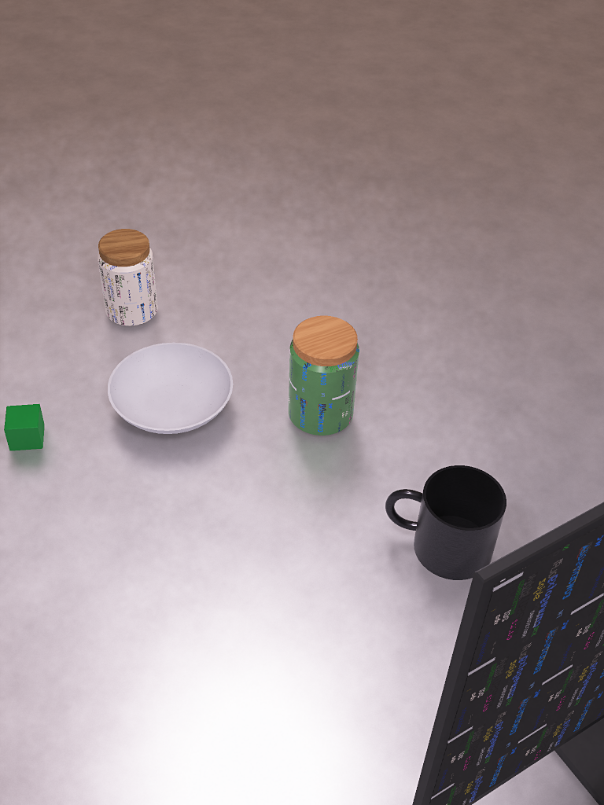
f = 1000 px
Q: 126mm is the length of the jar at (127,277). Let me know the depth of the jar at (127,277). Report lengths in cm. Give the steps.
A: Physical size = 12.6 cm (from the question)
Edge pixels: (121, 228), (133, 325)
Apparent size = √((133 − 121)² + (325 − 228)²) = 98 px
Distance from the camera = focal length × physical size ÷ apparent size = 1000 × 12.6 ÷ 98 = 128.6 cm
